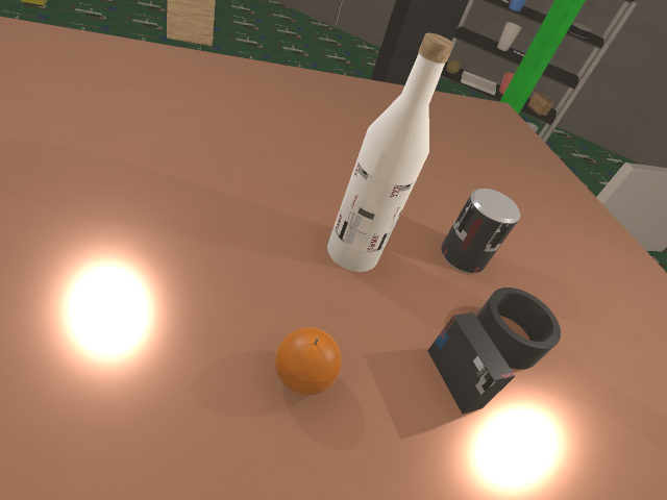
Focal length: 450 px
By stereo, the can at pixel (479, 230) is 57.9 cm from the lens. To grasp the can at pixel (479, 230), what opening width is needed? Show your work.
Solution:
Depth ≈ 57.9 cm (given)
Edge pixels: (457, 218), (500, 243)
Span in pixels = √((500 - 457)² + (243 - 218)²) = 50 px
Real span = depth × span in pixels / focal length = 57.9 × 50 / 450 = 6.4 cm
